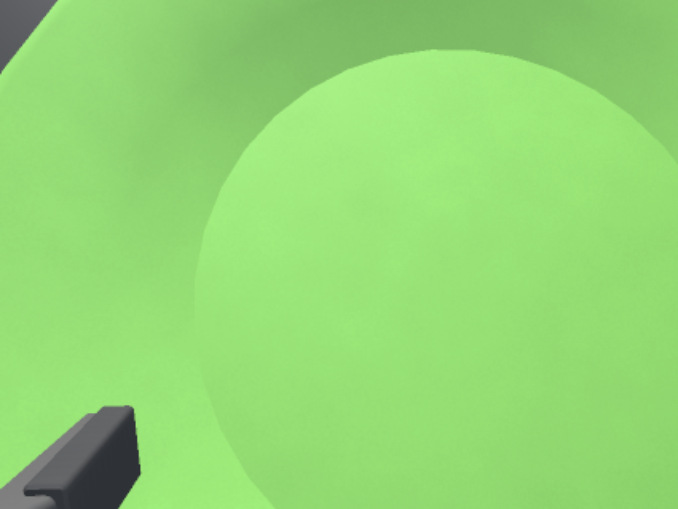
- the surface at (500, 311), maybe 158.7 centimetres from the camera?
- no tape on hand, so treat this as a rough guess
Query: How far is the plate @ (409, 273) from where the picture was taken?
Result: ~16.2 centimetres.
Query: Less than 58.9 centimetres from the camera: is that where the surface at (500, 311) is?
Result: Yes.
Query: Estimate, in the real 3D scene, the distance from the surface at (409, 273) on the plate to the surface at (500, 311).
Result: ~2.7 centimetres.
